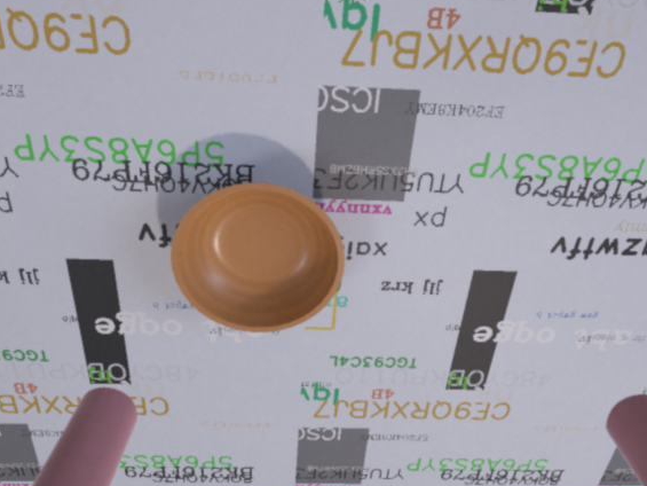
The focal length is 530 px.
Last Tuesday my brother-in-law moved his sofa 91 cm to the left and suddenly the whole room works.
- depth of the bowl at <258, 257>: 25.7 cm
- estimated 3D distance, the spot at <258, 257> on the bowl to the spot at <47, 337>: 12.6 cm
